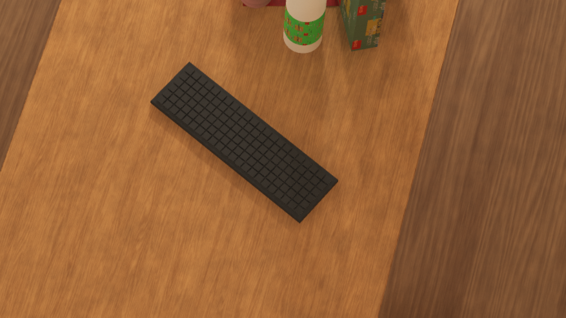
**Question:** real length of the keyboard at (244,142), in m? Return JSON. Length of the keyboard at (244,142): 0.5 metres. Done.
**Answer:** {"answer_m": 0.5}

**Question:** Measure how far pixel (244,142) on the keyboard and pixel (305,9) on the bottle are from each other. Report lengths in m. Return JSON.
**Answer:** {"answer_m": 0.4}

